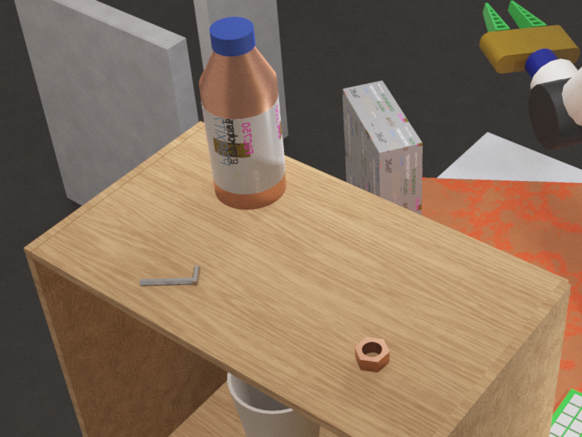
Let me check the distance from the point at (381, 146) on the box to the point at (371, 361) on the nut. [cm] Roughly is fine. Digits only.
85

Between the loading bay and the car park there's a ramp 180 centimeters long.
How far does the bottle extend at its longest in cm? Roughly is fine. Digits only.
14

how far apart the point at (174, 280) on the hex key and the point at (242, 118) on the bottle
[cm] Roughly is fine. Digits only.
12

